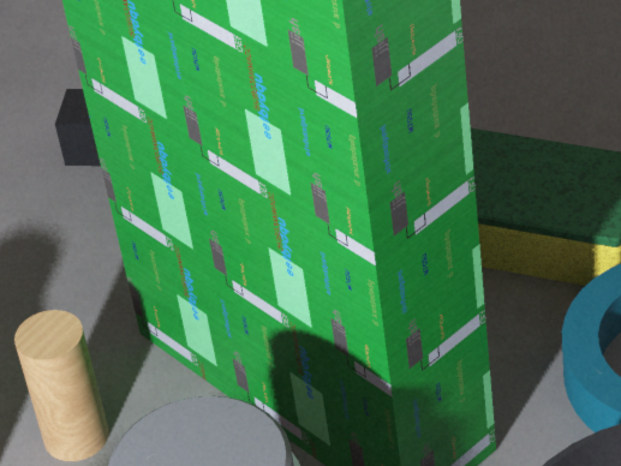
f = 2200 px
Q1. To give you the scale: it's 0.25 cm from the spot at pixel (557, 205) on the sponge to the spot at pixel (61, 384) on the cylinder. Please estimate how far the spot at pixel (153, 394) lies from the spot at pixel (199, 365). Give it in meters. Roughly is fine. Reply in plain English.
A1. I'd say 0.03 m.

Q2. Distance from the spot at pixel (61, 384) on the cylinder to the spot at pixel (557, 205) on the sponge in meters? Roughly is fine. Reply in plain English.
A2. It looks closer to 0.25 m, so I'd double-check that 0.25 cm.

